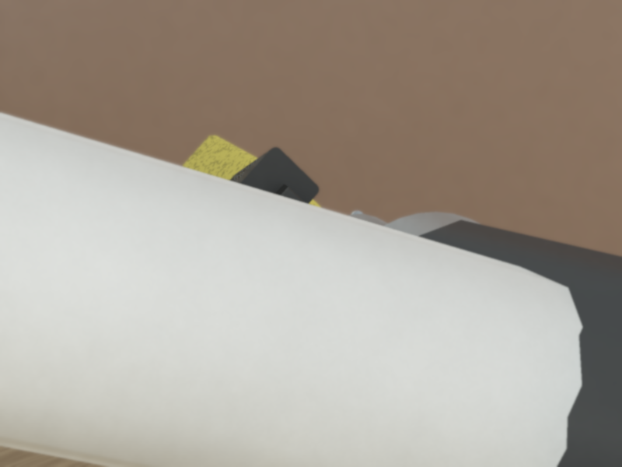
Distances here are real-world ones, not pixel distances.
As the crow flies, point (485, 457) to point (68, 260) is 119mm.
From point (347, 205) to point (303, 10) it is 418mm.
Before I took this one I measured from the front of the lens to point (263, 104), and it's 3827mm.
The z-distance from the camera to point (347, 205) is 3645mm.
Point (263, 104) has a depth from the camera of 3827mm.
